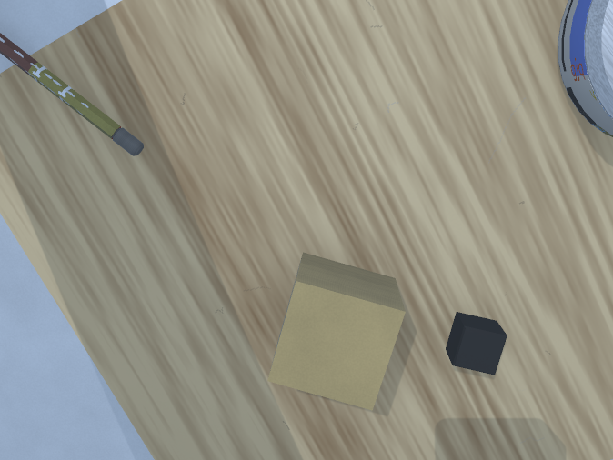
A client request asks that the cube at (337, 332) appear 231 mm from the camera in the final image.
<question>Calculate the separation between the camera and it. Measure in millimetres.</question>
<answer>227 mm.</answer>
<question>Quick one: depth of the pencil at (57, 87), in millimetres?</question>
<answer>249 mm.</answer>
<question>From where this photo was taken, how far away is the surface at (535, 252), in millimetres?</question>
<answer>259 mm.</answer>
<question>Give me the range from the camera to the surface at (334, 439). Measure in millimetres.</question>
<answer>285 mm.</answer>
